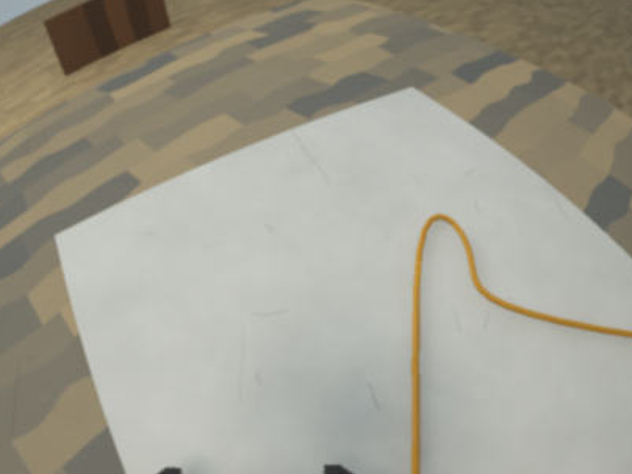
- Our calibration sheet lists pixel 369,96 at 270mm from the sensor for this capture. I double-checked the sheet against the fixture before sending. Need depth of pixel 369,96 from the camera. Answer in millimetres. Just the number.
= 270
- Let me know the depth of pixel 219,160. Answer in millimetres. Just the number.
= 227
